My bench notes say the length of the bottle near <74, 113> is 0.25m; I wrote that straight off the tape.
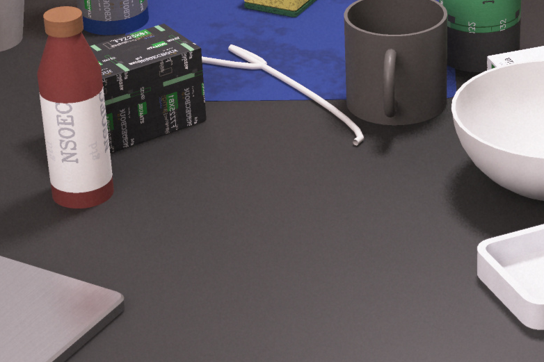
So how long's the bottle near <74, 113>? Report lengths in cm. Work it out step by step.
Actual size = 25.0 cm (as stated)
Answer: 25.0 cm
